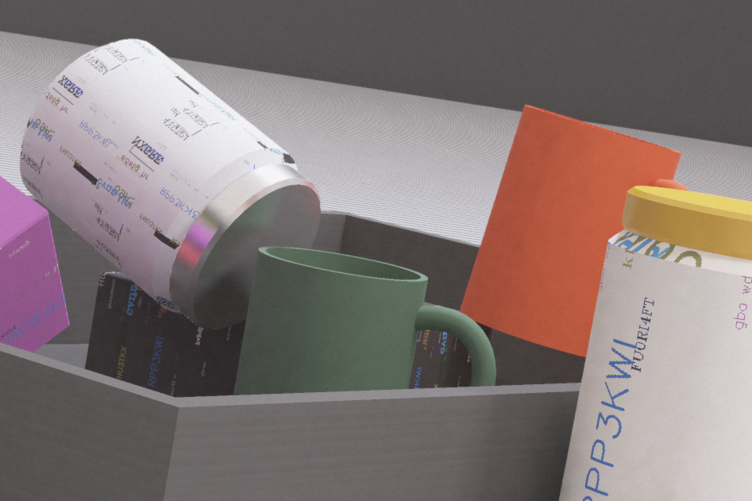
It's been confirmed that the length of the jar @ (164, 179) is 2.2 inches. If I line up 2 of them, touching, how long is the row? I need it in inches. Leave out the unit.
4.4
